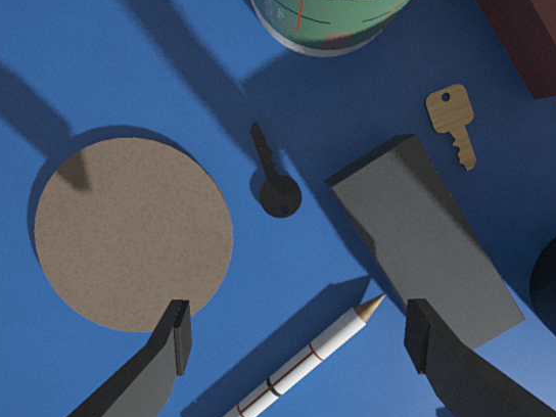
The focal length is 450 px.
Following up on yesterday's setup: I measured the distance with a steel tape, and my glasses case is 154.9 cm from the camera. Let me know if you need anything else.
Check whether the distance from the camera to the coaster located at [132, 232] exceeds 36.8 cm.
No.
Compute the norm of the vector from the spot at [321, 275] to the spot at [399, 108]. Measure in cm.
Around 8.5 cm, point to point.
